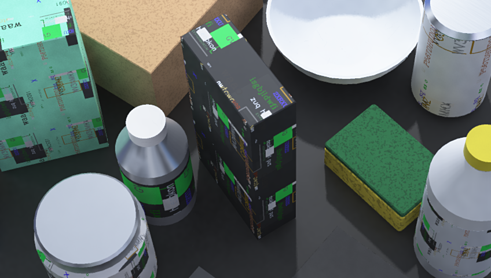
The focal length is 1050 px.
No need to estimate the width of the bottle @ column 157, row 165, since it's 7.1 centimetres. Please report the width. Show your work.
Real span ≈ 7.1 cm (given)
There's nothing to calculate: the width is 7.1 cm.
